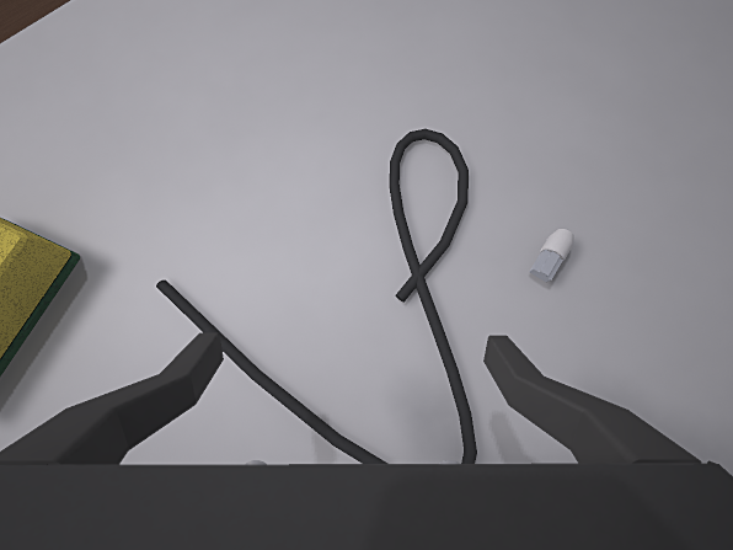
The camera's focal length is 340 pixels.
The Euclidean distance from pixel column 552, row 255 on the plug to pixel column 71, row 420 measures 8.6 inches.
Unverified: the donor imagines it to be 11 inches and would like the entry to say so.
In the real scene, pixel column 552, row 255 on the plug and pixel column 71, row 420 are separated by 8.6 inches, point to point.
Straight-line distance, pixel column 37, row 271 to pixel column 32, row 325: 1.4 inches.
